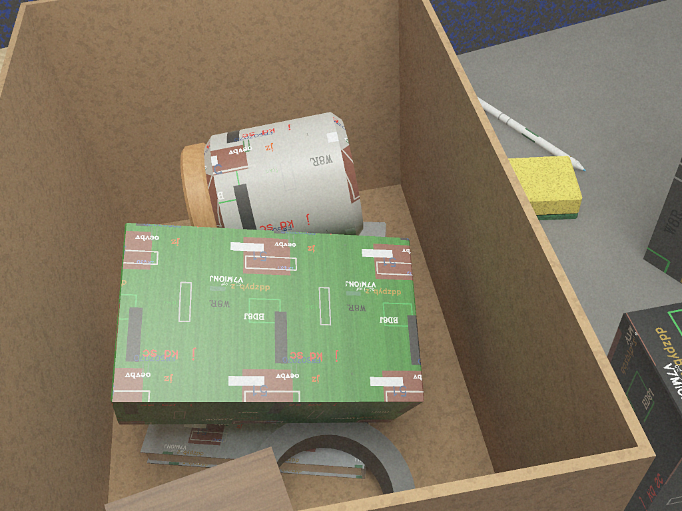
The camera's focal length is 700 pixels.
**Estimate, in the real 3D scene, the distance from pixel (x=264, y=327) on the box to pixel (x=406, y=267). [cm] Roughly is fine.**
around 9 cm

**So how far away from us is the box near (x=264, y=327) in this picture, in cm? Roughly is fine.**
around 38 cm

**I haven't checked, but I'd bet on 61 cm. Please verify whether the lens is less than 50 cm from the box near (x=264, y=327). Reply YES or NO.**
YES

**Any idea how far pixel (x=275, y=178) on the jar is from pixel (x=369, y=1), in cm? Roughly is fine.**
around 17 cm

